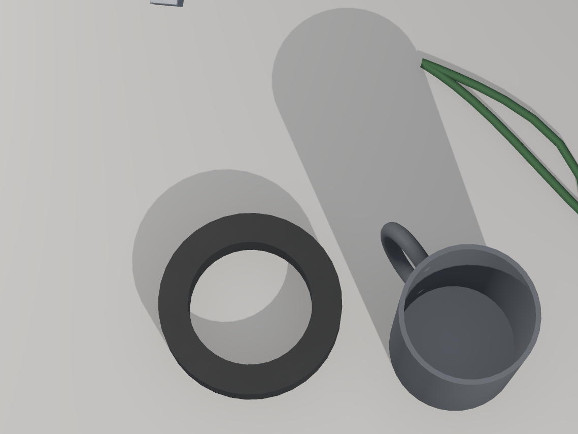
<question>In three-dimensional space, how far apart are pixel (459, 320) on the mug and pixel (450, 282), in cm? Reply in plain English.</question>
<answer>Roughly 2.6 cm.</answer>
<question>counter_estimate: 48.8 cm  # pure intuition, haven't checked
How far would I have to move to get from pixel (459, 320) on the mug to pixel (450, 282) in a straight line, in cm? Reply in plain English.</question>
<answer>Just about 2.6 cm.</answer>
